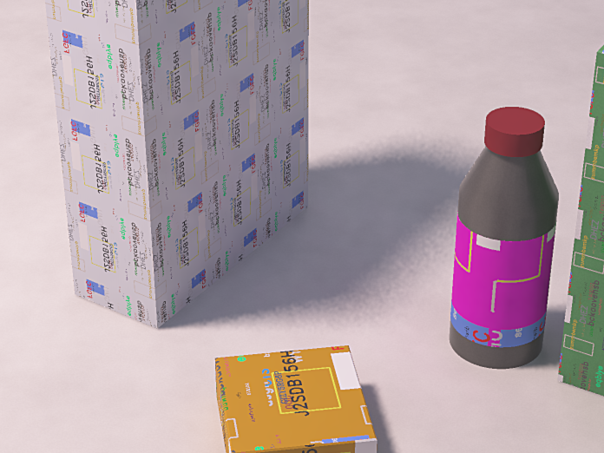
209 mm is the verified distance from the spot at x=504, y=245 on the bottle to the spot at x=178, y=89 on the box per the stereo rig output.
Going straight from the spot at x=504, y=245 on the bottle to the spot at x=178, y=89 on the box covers 209 mm.
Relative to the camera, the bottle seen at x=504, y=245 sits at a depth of 840 mm.
